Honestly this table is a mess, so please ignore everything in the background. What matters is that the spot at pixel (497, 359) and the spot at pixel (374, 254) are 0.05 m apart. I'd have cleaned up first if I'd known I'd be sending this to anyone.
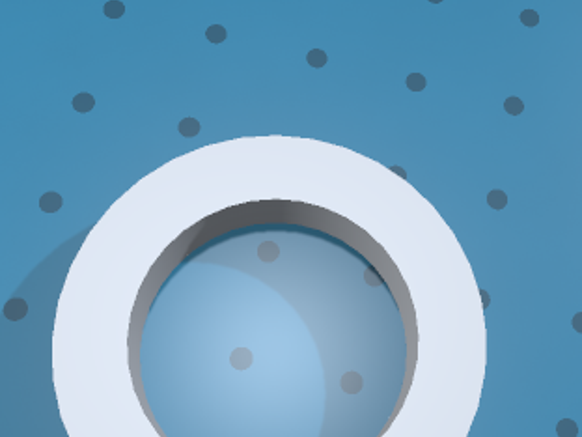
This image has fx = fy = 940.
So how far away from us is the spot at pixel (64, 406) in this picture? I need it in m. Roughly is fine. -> 0.25 m
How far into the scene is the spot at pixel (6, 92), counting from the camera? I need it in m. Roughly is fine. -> 0.3 m
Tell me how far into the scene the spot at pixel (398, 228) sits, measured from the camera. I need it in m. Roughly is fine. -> 0.27 m
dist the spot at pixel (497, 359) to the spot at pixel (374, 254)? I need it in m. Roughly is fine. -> 0.05 m
